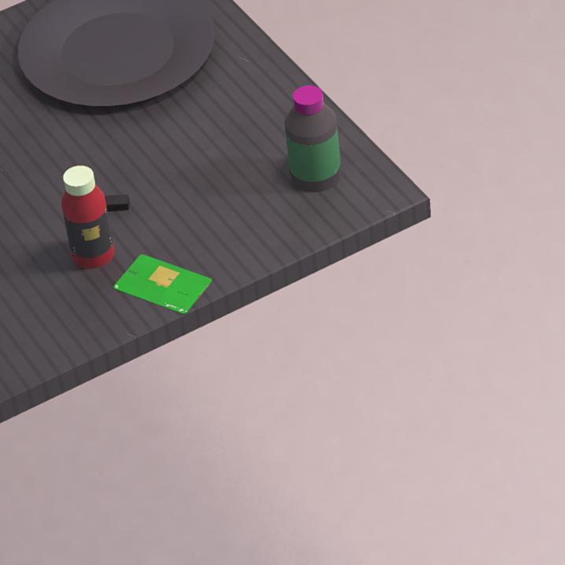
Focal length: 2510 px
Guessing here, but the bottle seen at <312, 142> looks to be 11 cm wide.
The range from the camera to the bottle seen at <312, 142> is 254 cm.
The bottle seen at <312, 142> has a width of 5 cm.
